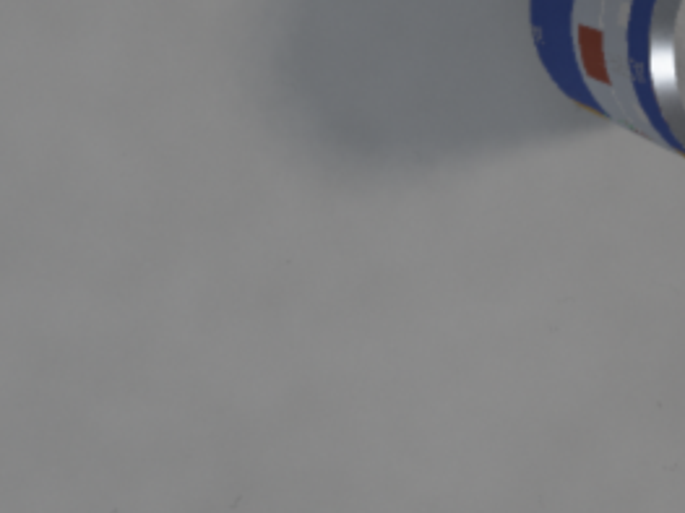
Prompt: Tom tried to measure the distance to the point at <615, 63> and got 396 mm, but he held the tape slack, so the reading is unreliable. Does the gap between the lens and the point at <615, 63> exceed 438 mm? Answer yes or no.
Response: no

